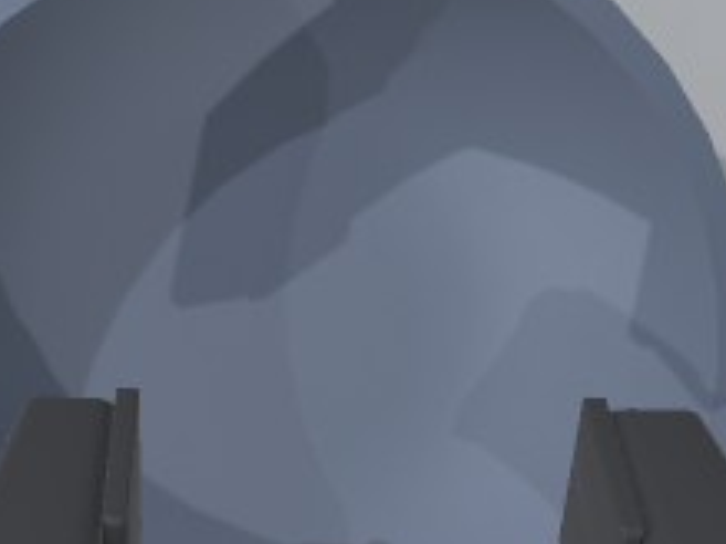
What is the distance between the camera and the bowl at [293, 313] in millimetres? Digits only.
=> 143
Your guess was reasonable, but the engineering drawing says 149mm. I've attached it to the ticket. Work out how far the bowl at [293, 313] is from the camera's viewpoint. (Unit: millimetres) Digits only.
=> 149
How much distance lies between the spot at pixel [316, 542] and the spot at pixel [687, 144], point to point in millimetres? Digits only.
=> 52
